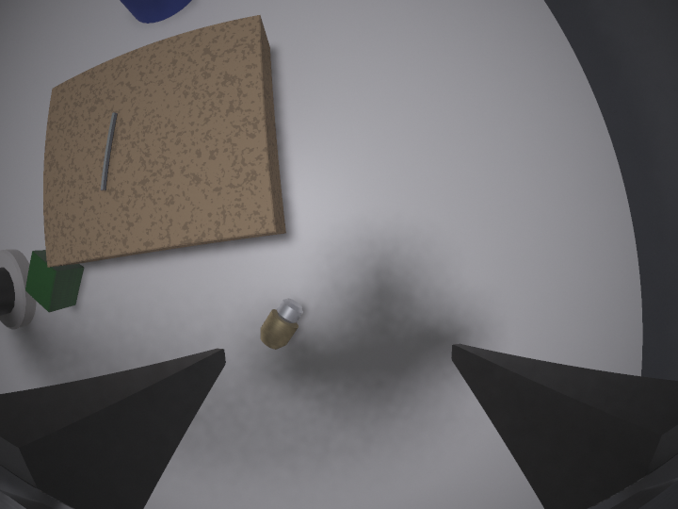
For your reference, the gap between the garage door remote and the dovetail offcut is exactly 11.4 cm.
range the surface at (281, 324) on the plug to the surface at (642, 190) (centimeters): 45.2
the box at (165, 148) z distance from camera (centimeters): 18.6
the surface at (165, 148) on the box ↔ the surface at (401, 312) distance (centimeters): 21.2
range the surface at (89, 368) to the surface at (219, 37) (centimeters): 32.3
